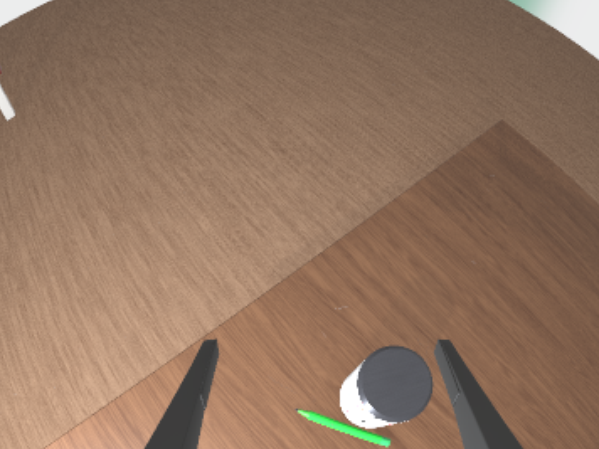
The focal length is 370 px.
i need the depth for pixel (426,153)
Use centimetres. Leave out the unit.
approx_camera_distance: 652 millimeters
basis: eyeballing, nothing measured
160.9
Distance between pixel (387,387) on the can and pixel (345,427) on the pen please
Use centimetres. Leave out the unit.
10.7
